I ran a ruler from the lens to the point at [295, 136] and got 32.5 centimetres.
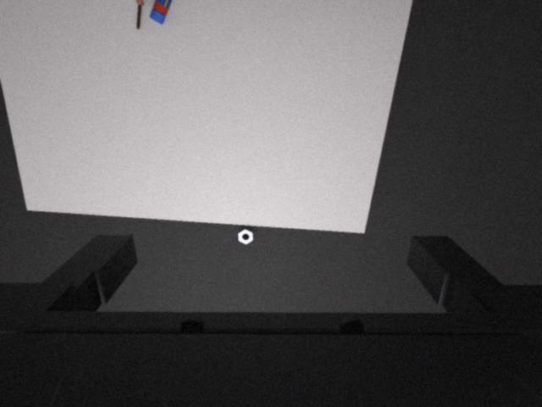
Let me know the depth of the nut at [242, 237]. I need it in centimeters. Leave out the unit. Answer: 36.2
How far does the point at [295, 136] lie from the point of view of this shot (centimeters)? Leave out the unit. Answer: 32.5
